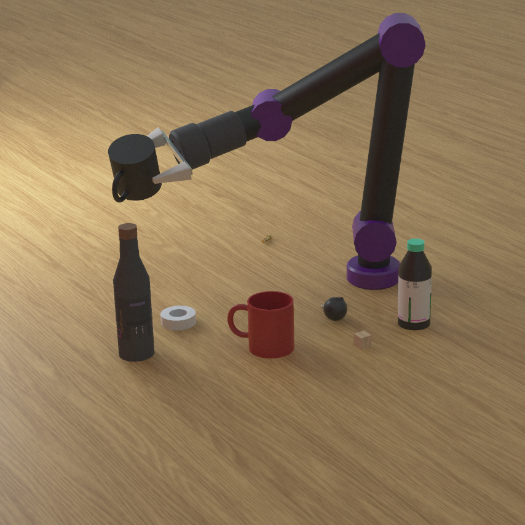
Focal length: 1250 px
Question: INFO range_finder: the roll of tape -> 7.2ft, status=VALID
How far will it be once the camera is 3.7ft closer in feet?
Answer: 3.5ft

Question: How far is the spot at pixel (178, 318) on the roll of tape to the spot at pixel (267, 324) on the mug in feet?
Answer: approximately 0.7ft

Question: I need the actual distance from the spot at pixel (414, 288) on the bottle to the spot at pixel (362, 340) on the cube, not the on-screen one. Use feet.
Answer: approximately 0.4ft

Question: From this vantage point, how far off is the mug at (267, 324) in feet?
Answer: approximately 6.8ft

